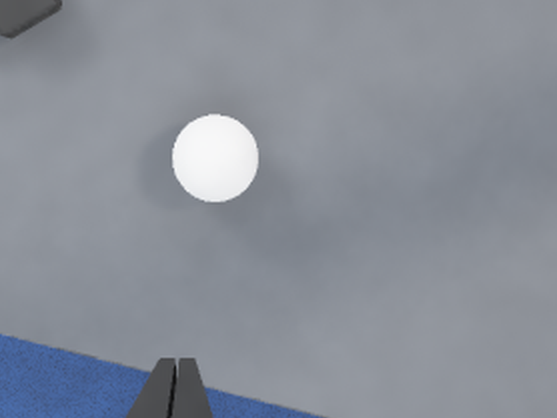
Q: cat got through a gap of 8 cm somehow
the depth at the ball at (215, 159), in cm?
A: 33
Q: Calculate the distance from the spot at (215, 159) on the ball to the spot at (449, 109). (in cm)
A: 14
